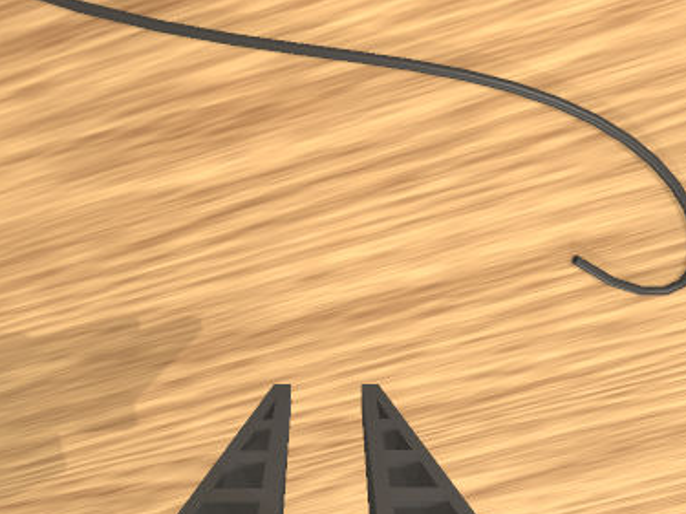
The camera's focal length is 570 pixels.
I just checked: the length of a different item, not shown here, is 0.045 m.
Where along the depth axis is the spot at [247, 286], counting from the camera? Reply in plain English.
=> Roughly 0.221 m.
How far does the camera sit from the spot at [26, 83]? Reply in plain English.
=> 0.186 m from the camera.
